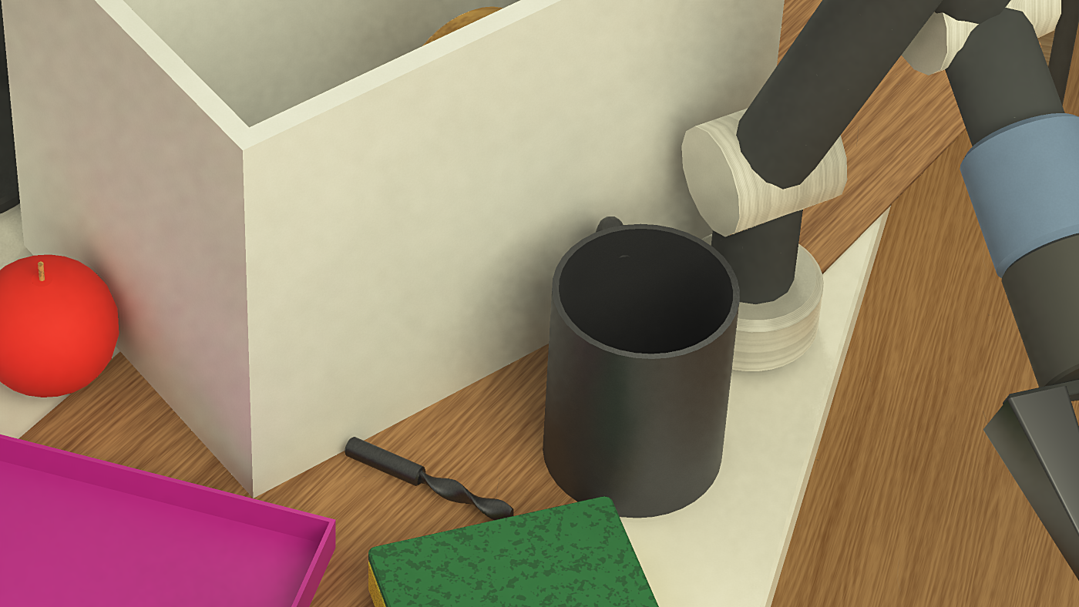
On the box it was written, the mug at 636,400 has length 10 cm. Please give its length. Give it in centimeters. 10
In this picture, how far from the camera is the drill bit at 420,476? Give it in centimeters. 122
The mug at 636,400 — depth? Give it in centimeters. 118
